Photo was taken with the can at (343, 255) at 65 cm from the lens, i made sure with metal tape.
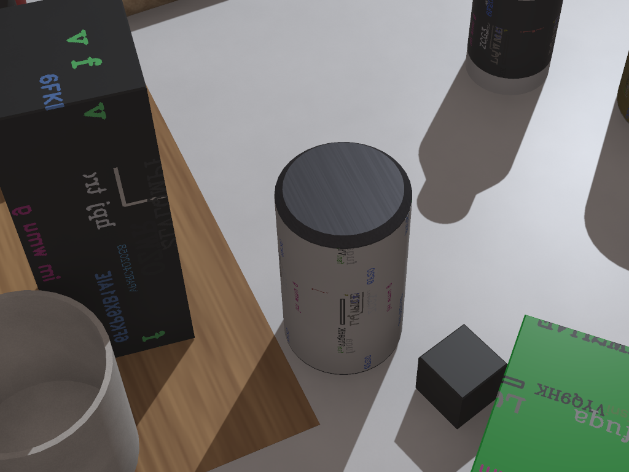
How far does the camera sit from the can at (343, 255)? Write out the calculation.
Depth ≈ 65.0 cm (your figure)
No estimate is needed, so the answer is 65.0 cm.
